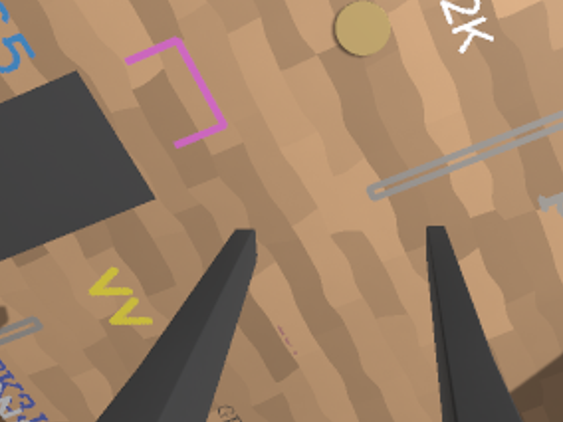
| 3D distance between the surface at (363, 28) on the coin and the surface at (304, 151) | 7 cm |
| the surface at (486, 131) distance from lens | 30 cm |
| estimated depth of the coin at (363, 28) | 28 cm |
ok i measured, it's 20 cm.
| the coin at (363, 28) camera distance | 20 cm |
